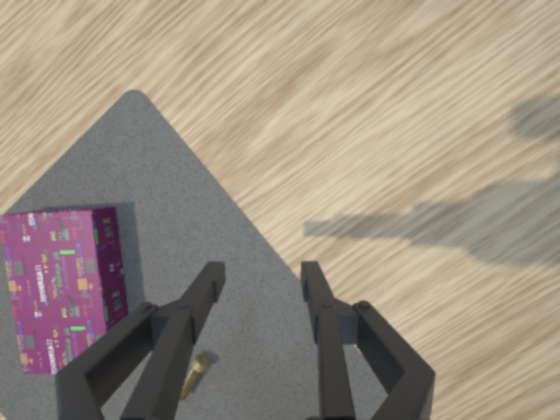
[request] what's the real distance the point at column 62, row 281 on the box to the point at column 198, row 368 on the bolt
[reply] Approx. 136 mm
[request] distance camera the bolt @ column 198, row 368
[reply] Approx. 250 mm
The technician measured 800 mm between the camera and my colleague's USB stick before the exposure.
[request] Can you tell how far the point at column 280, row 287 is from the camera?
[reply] Approx. 251 mm
